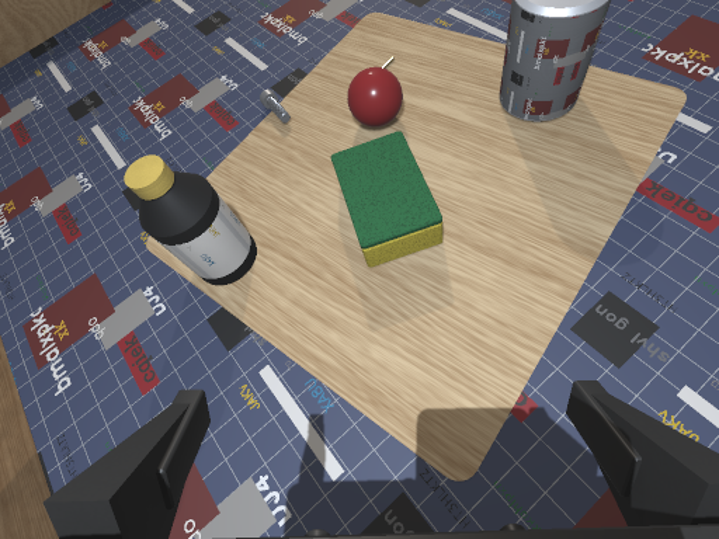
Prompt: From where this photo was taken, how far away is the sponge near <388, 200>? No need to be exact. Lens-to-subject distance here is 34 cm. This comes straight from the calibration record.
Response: 34 cm

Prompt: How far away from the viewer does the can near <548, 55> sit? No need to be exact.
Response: 33 cm

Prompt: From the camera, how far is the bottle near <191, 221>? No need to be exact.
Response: 30 cm

